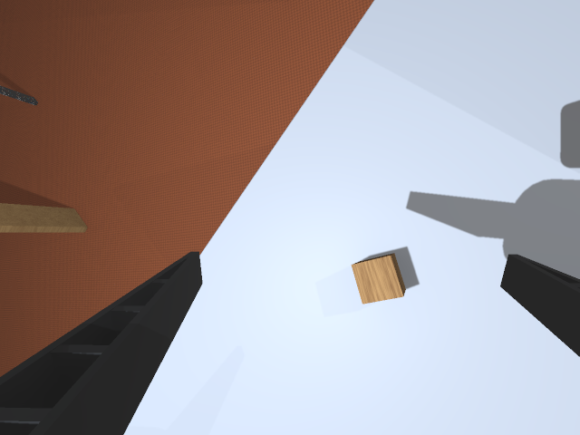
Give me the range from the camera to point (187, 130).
~1516 mm.

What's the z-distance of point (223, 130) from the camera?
~1417 mm.

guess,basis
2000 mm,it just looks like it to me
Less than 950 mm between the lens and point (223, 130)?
No.

